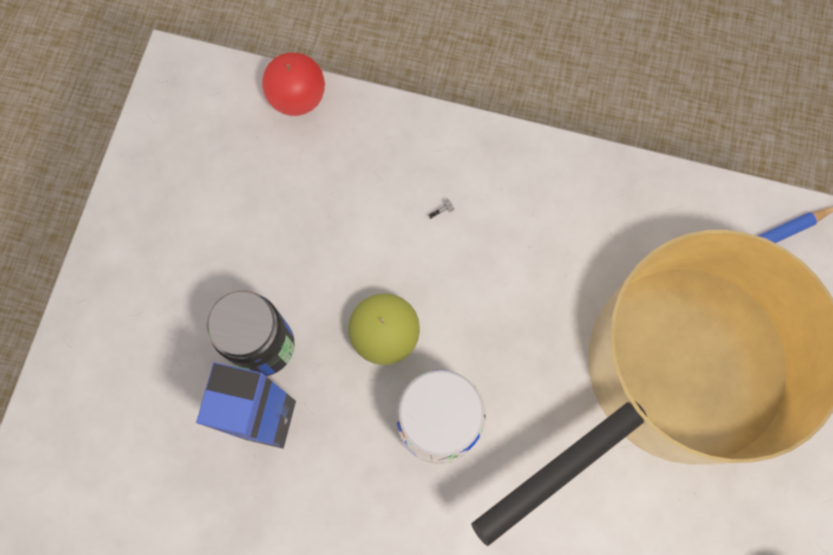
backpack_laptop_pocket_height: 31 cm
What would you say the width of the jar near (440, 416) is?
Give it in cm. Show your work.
Distance ~ 71.9 cm
Opposite edges: (407, 448), (472, 383)
Span in pixels = sqrt((472 - 407)**2 + (448 - 383)**2) = 92 px
Focal length ~ 860 px
Real span = distance * span in pixels / focal length = 71.9 * 92 / 860 = 7.7 cm
